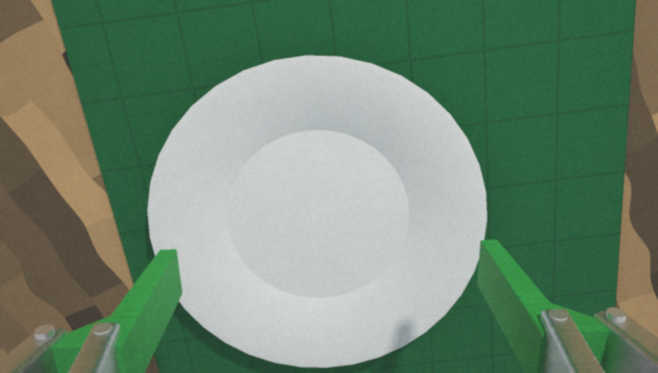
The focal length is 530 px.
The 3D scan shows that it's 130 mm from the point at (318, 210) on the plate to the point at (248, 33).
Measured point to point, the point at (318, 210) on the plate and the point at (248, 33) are 130 mm apart.
